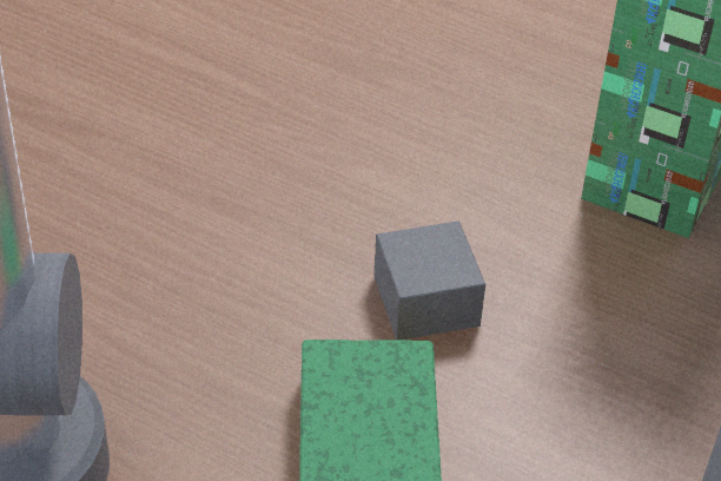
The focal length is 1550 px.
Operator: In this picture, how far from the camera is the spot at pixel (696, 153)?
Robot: 777 millimeters
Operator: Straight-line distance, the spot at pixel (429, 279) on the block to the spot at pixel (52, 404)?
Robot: 210 millimeters
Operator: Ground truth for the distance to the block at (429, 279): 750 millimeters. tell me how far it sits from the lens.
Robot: 750 millimeters
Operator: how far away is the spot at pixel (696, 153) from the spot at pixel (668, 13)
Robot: 82 millimeters
